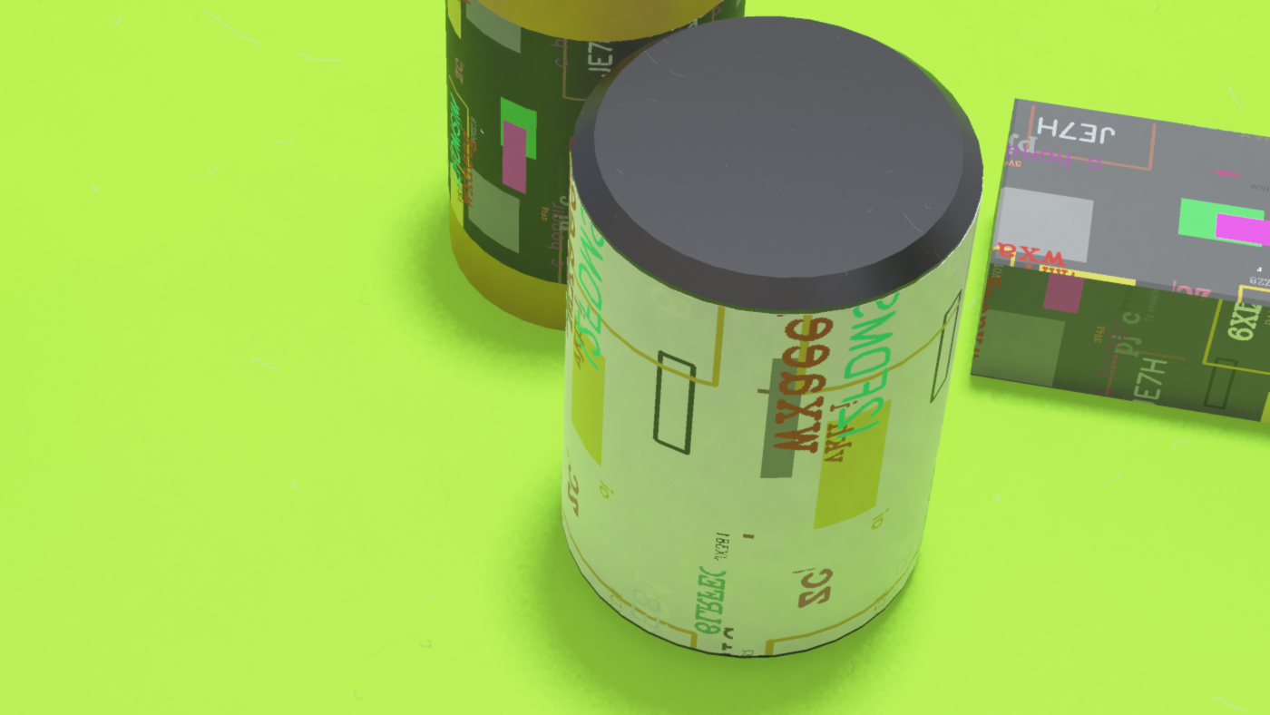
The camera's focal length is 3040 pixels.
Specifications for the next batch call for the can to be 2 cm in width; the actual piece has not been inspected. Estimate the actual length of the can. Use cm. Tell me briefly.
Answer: Roughly 12.6 cm.
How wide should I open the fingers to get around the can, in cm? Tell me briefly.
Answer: About 7.2 cm across.
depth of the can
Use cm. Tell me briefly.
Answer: 52.5 cm from the camera.
